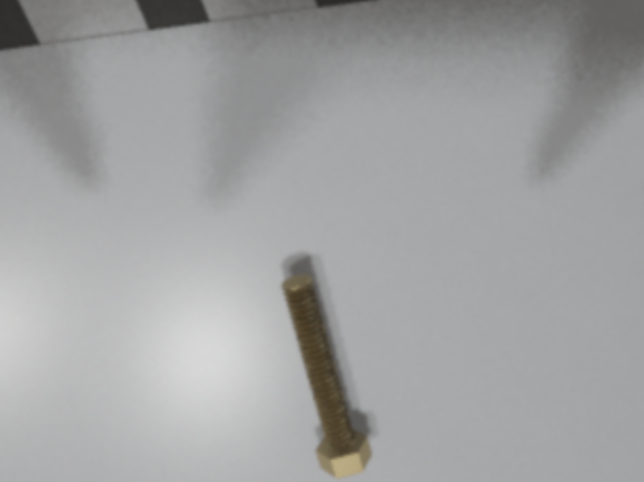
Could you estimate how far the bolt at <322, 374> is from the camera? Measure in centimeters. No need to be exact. 18 centimeters.
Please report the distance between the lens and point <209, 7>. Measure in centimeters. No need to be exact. 17 centimeters.
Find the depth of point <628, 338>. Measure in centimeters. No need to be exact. 20 centimeters.
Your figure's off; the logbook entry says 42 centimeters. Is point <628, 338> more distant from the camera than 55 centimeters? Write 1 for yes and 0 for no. 0
